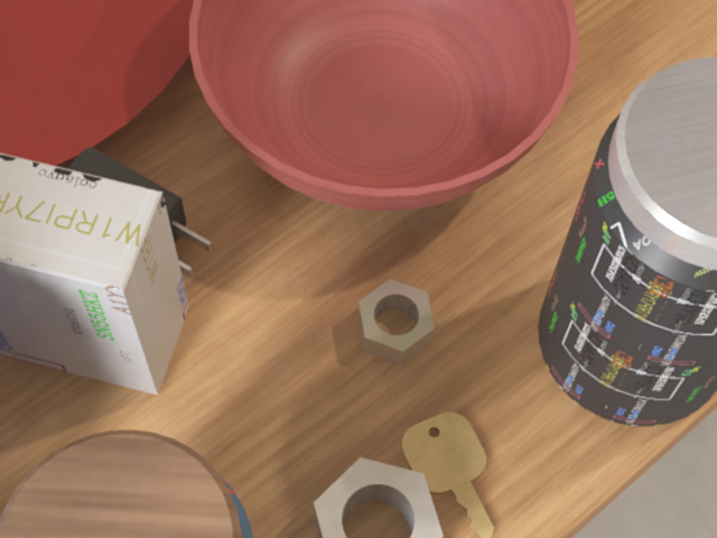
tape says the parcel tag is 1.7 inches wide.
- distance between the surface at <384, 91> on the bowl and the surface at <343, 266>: 3.2 inches
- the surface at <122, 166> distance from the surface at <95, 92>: 1.8 inches
